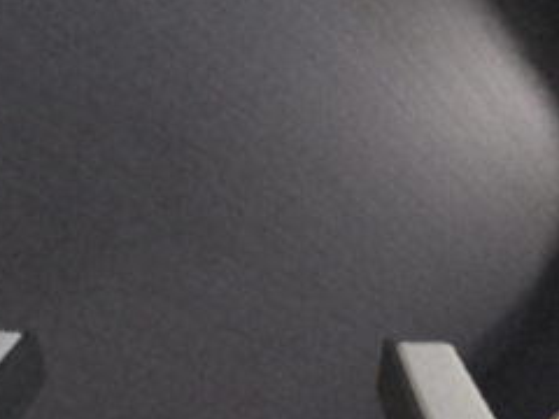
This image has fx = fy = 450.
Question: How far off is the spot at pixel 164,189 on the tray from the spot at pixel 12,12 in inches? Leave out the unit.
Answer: 2.2

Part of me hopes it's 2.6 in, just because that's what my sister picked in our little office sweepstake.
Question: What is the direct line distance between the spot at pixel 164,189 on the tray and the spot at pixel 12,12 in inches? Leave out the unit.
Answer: 2.2

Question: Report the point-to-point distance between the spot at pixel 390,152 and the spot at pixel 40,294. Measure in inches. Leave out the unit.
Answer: 4.8

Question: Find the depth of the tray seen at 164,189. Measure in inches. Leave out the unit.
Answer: 5.3

